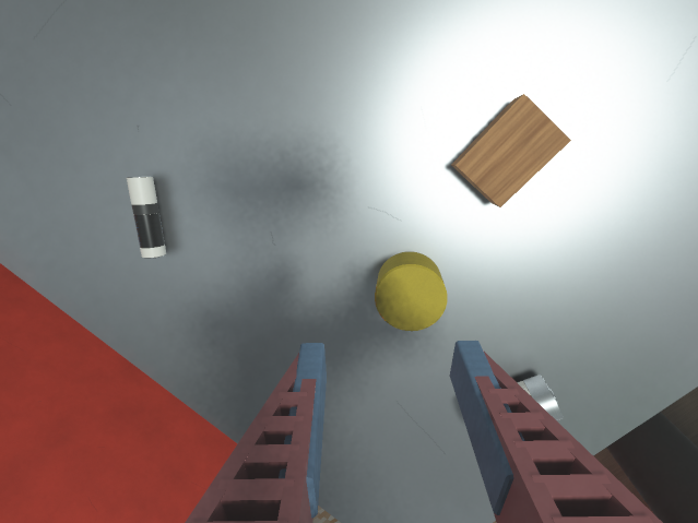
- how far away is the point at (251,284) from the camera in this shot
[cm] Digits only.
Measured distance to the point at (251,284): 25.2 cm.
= 25.2
